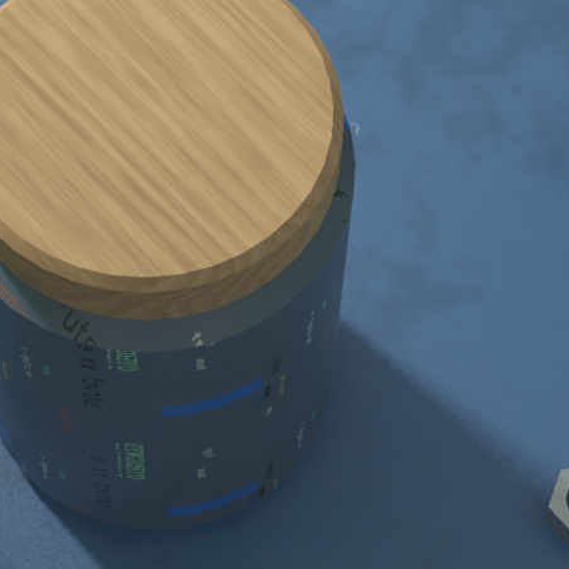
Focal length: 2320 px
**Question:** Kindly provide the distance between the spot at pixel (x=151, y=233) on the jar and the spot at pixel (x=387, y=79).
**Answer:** About 16.6 cm.

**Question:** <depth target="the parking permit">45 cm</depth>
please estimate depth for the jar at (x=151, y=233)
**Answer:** About 40.9 cm.

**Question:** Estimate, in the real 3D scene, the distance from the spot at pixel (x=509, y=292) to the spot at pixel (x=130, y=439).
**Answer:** About 11.8 cm.

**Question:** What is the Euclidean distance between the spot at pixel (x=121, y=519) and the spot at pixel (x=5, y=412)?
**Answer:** About 3.7 cm.

